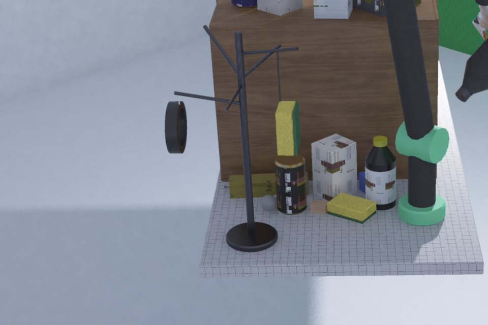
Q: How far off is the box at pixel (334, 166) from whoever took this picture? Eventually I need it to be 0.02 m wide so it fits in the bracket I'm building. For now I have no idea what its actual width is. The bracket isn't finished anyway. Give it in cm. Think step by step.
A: True size ≈ 9.8 cm
Edges: (312, 168), (356, 166)
Size in the image = √((356 - 312)² + (168 - 166)²) = 44 px
Focal length ≈ 1120 px
Depth = focal length × true size / size in the image = 1120 × 9.8 / 44 = 249.5 cm
